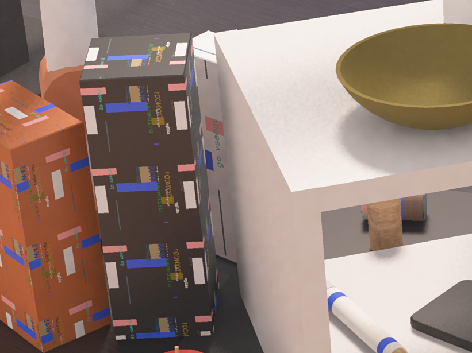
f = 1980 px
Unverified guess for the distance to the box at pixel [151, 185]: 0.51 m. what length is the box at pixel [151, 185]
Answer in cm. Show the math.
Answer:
Depth ≈ 142.3 cm
Edges: (133, 36), (165, 337)
Apparent size = sqrt((165 - 133)^2 + (337 - 36)^2) = 303 px
Physical size = depth * apparent size / focal length = 142.3 * 303 / 1980 = 21.8 cm
